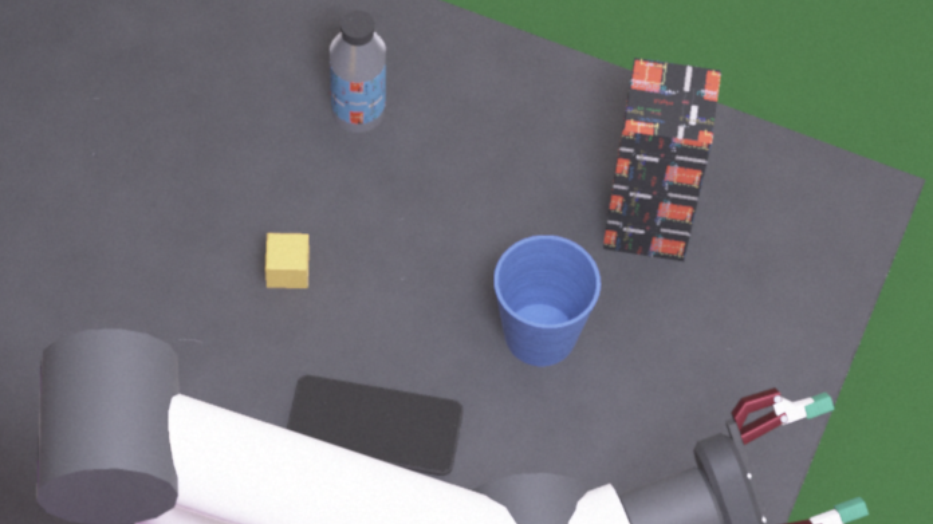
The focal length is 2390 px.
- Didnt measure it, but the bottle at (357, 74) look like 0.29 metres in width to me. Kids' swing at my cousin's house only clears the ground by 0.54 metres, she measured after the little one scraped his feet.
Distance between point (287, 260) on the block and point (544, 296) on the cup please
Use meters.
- 0.23 metres
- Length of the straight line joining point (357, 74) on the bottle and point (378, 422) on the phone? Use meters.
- 0.32 metres
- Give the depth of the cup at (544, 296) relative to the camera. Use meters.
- 2.12 metres
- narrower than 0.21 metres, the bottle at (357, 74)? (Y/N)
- Y
